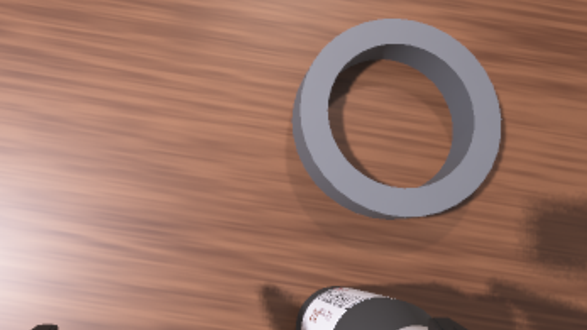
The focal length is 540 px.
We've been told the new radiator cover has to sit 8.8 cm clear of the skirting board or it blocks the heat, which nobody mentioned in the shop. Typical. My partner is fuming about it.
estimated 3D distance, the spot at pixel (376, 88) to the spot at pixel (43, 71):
18.4 cm
